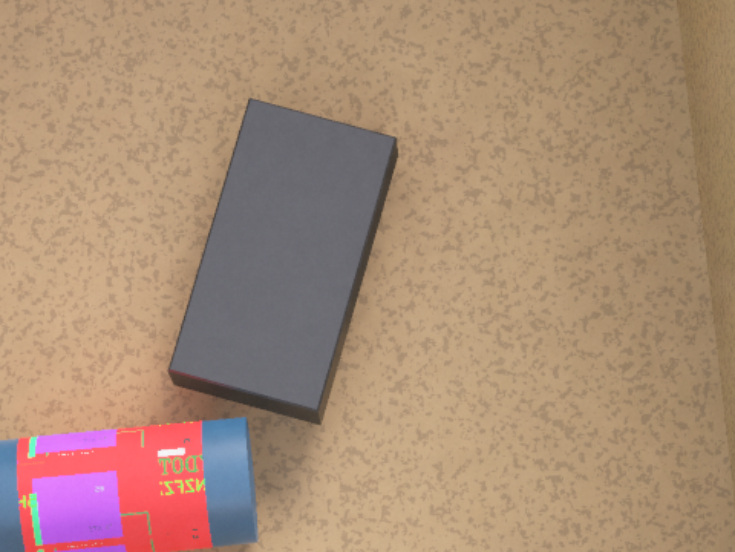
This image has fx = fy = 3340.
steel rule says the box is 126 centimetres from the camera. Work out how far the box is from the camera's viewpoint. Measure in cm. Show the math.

Distance from the camera = 126.0 cm (from the question)
No estimate is needed, so the answer is 126.0 cm.
